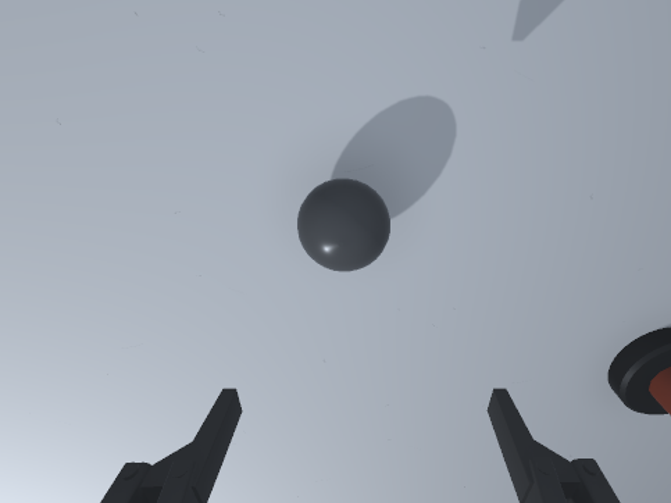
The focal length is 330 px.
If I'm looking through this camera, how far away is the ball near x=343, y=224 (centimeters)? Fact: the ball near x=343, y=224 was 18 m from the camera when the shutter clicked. I think there's been a mix-up: it looks like 18.1 cm, not 18 m.
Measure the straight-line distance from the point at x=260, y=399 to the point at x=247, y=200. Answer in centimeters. About 19.6 cm.
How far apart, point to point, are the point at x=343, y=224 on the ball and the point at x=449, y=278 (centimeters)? About 11.5 cm.
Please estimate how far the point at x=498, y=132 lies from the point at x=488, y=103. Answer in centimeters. About 1.9 cm.
